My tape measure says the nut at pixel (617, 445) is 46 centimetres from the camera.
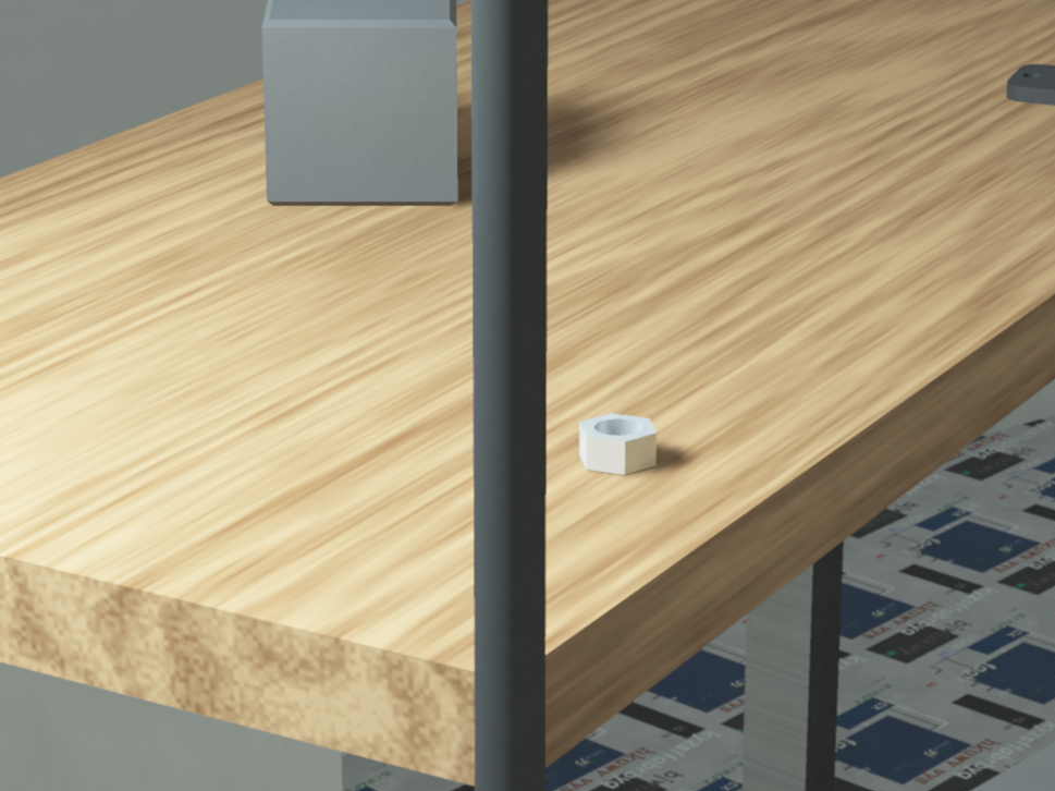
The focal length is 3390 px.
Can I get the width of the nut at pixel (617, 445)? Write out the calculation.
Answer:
Depth = 46.0 cm, as given
Opposite edges: (579, 444), (655, 444)
Size in pixels = 655 - 579 = 76 px
Real size = depth * size in pixels / focal length = 46.0 * 76 / 3390 = 1.0 cm
